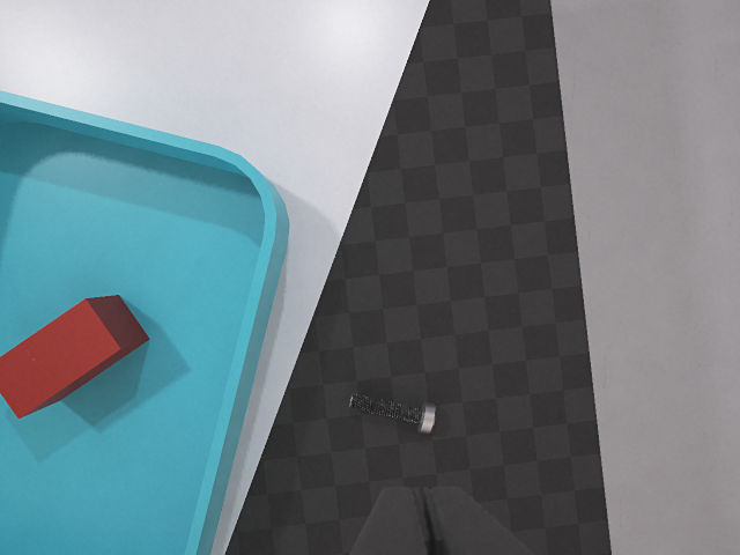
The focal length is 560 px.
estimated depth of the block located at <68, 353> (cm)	25
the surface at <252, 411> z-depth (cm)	28.9
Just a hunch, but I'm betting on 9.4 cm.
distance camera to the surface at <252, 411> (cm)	28.9
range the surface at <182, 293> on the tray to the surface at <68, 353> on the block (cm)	5.8
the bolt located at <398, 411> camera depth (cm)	28
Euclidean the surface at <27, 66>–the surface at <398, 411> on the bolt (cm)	25.5
